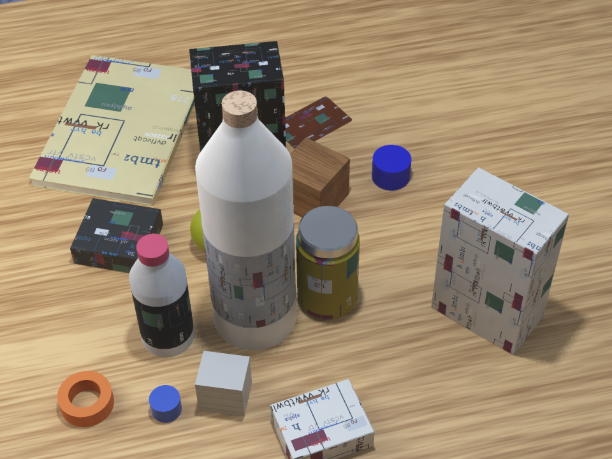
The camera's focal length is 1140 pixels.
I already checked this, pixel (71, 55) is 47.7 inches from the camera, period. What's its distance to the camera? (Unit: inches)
47.7 inches.
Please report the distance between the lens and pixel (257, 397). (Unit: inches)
~37 inches.
